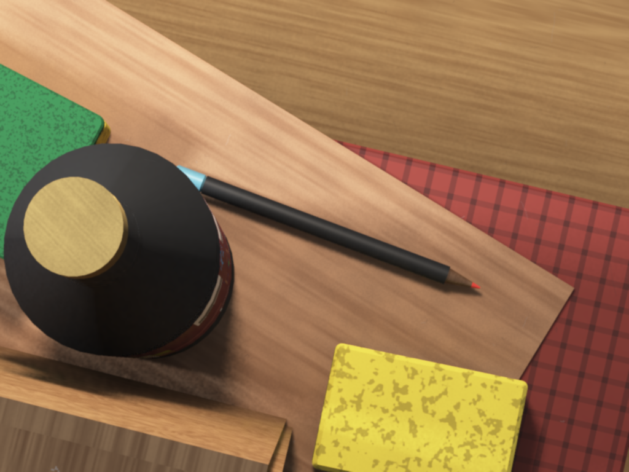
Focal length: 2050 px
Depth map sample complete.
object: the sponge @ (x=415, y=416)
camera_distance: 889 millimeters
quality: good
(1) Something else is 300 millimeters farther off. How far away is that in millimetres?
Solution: 1189
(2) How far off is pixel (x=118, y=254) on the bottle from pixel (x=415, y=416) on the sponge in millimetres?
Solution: 291
